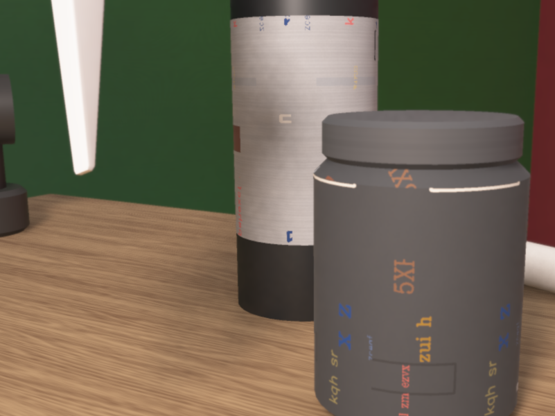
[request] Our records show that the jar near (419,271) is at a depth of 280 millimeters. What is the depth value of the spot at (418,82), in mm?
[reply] 3676
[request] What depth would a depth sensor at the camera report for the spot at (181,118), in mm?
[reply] 3147
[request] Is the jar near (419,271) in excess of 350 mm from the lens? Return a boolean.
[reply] false
